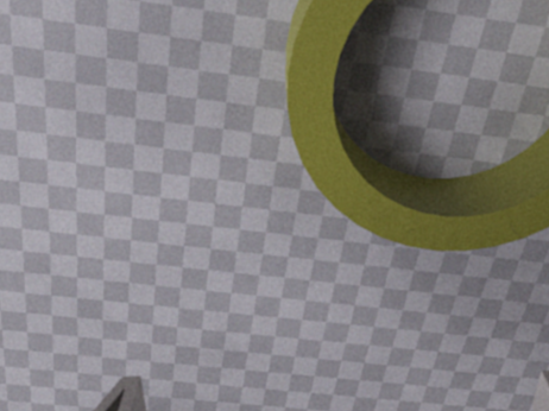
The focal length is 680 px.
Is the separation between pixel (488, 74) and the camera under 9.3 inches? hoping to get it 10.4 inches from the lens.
Yes

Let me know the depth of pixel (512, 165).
8.2 inches

